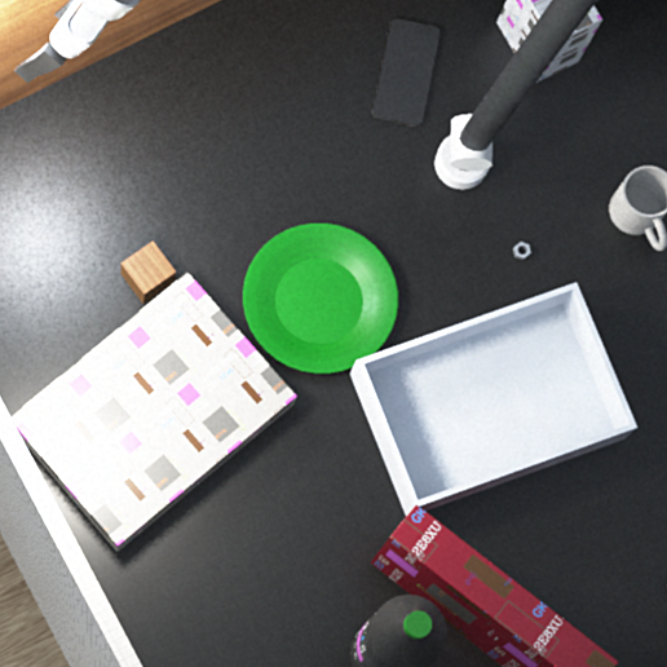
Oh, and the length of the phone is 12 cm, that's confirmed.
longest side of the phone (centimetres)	12
